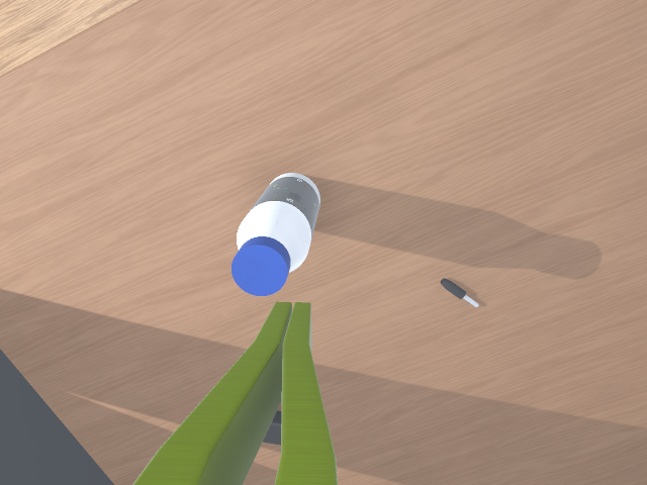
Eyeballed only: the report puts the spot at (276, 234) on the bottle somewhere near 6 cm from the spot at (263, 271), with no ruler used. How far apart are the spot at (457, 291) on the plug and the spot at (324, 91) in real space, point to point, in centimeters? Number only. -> 20
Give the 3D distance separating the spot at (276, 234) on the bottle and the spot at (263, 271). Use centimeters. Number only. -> 2.5
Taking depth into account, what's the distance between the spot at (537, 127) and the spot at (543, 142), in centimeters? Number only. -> 1.3
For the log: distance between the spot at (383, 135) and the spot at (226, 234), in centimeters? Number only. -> 15.5
